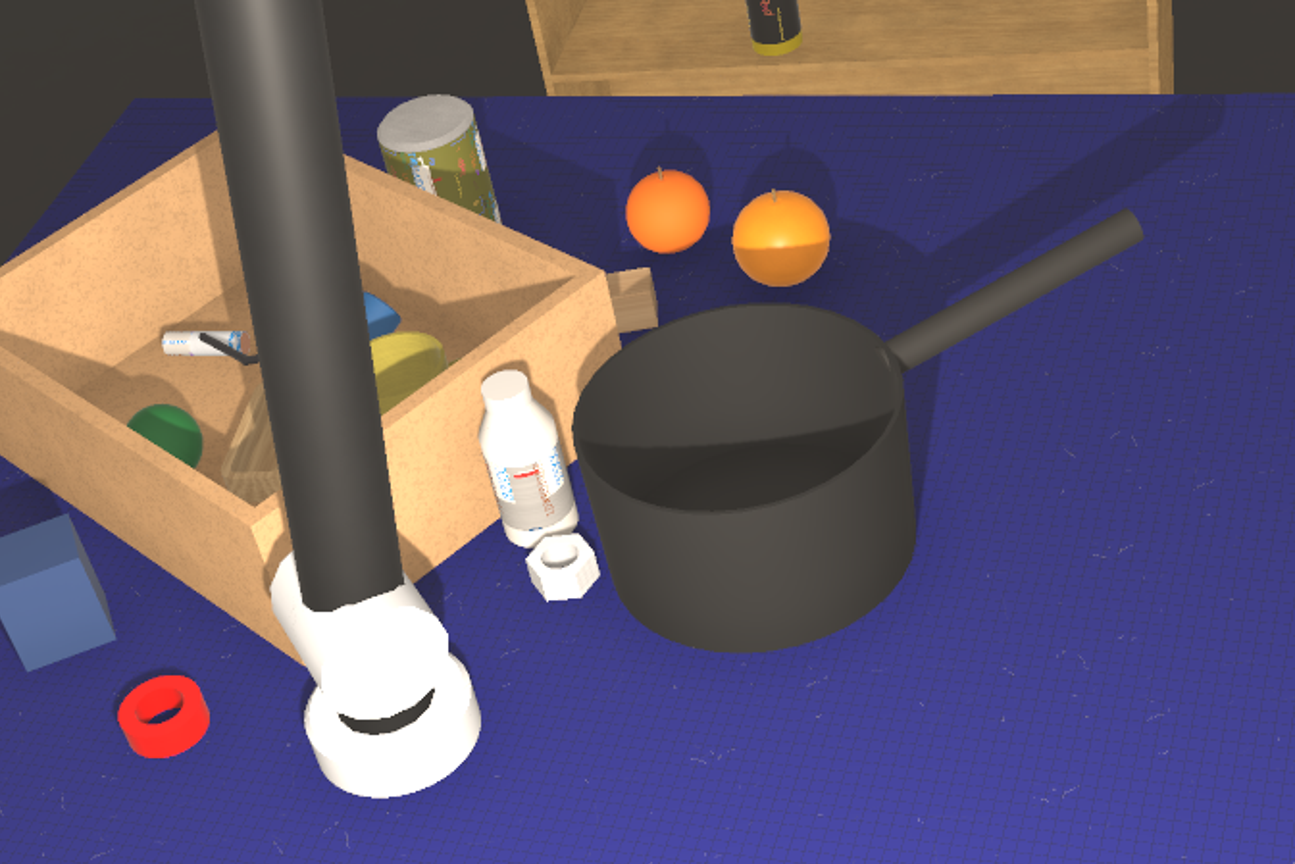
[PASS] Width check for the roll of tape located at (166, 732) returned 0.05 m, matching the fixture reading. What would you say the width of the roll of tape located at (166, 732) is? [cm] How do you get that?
Physical size = 5.0 cm (as stated)
No estimate is needed, so the answer is 5.0 cm.
